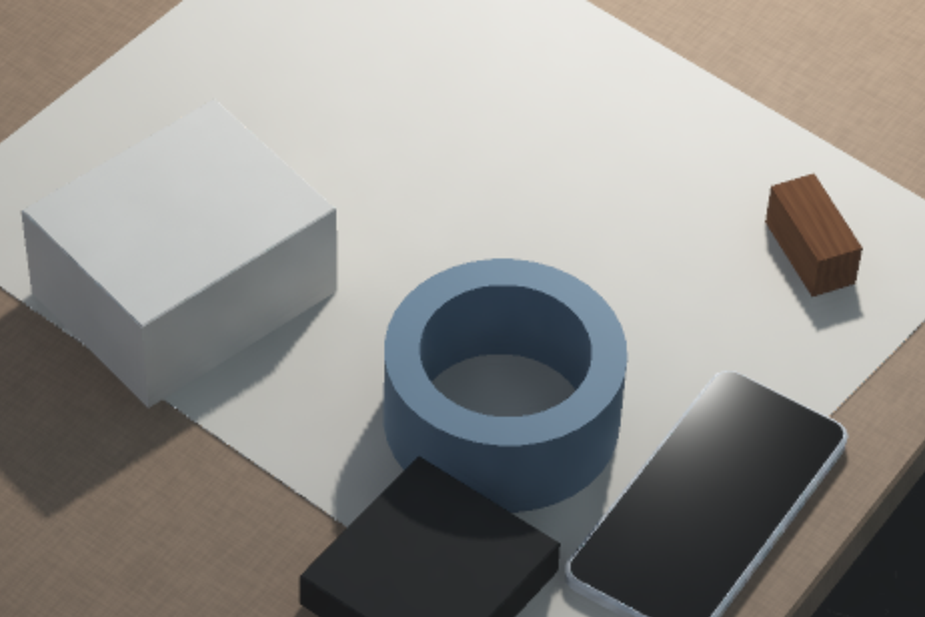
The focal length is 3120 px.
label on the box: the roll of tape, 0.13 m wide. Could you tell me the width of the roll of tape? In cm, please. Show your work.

Actual size = 13.0 cm, as given
No estimate is needed, so the answer is 13.0 cm.
